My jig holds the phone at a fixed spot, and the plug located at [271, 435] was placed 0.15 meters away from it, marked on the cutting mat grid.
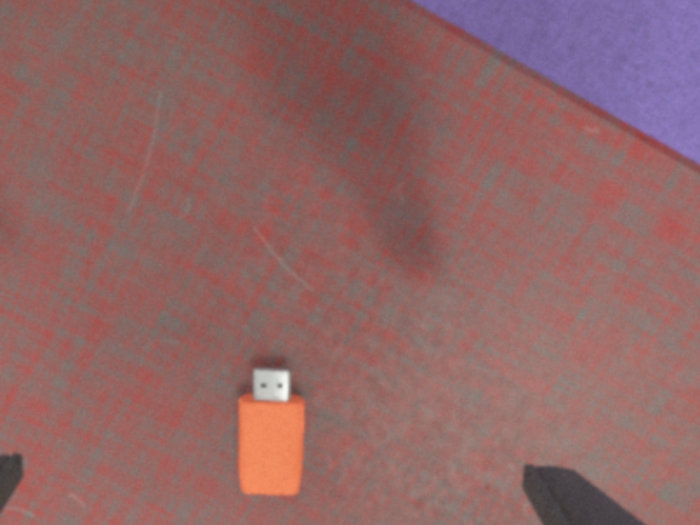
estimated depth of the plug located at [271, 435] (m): 0.15
